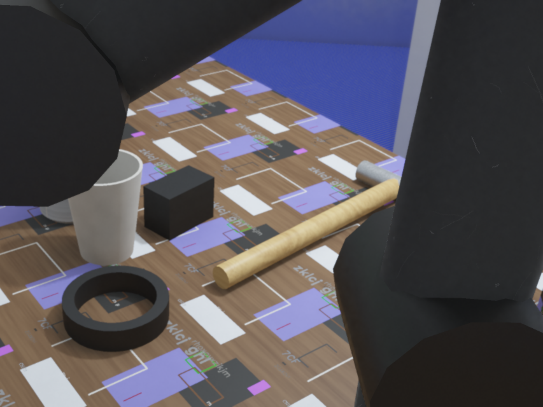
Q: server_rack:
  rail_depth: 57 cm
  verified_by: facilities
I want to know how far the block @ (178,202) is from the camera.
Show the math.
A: Physical size ≈ 8.7 cm
Endpoints: (144, 219), (214, 186)
Size in pixels = √((214 - 144)² + (219 - 186)²) = 77 px
Focal length ≈ 740 px
Depth = focal length × physical size / size in pixels = 740 × 8.7 / 77 = 83.6 cm
